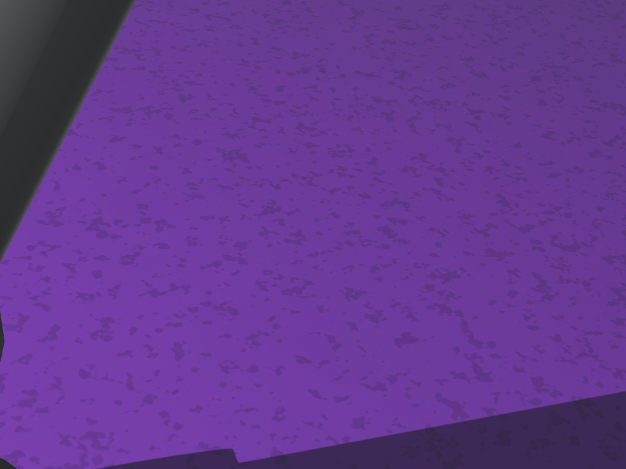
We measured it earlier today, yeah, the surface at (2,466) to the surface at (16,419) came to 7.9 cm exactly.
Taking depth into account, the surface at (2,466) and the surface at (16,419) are 7.9 cm apart.
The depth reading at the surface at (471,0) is 115.2 cm.
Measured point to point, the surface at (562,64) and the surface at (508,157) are 19.8 cm apart.
